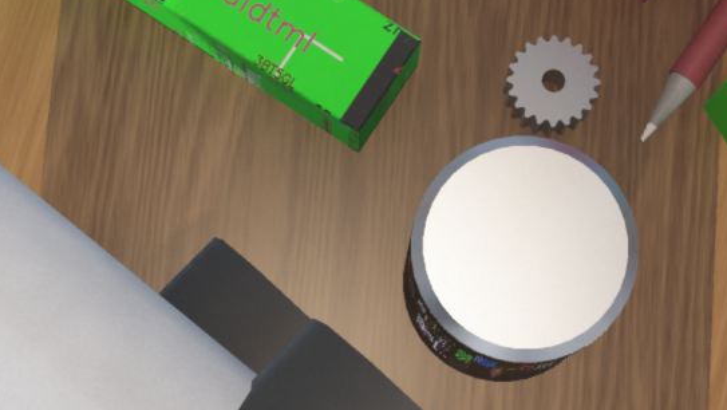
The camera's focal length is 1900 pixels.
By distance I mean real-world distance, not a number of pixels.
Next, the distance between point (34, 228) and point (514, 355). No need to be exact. 19 cm.
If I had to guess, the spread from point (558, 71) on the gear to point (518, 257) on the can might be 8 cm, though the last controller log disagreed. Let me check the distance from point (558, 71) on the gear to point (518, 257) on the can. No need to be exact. 12 cm.
